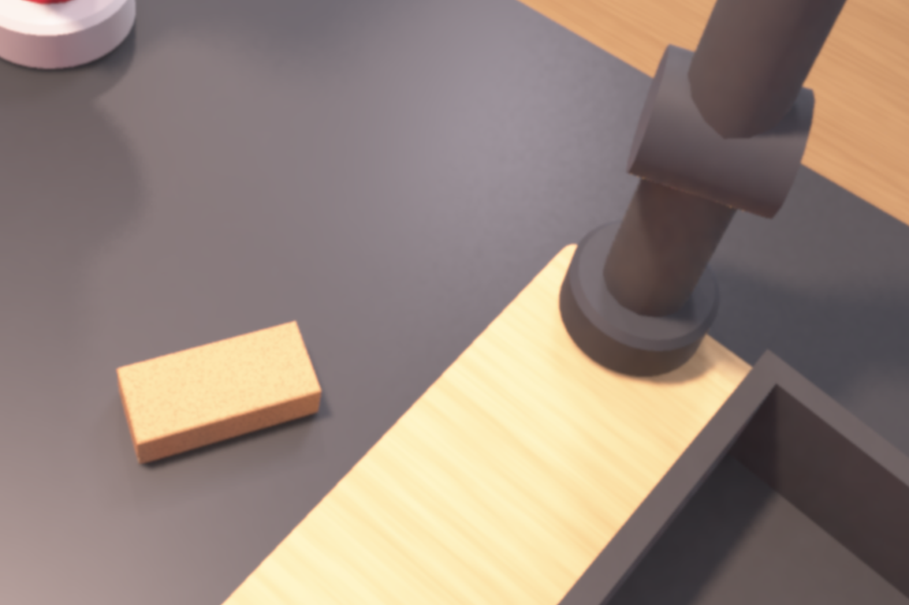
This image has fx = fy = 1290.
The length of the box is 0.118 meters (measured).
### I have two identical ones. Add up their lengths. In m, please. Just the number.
0.236

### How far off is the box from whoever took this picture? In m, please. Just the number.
0.816

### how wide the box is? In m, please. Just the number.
0.06

